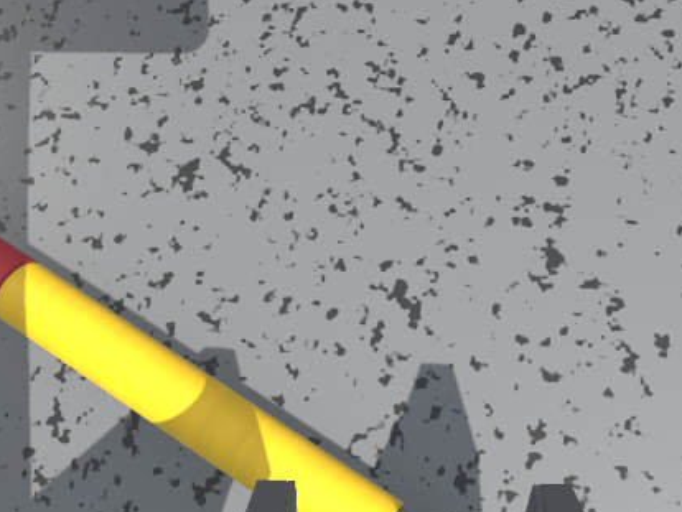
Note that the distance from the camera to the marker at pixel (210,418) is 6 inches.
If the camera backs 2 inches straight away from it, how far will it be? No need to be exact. 8 inches.
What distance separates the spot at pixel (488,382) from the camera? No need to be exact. About 6 inches.
